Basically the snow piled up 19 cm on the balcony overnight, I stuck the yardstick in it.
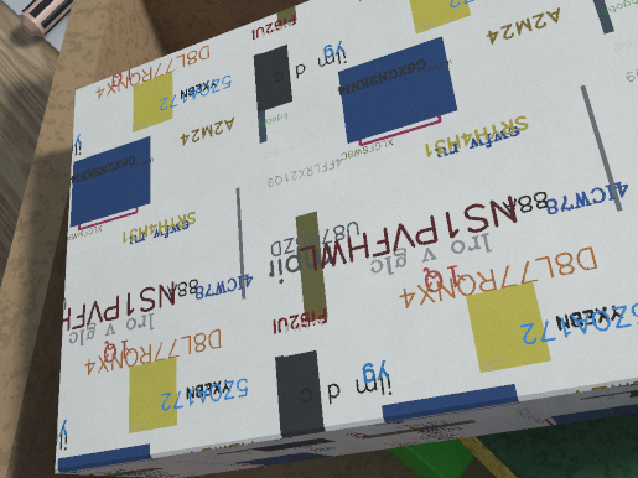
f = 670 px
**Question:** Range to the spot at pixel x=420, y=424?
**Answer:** 12.9 cm

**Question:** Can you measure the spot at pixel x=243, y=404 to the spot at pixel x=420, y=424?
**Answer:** 3.5 cm

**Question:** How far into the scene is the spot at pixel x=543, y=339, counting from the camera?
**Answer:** 11.5 cm

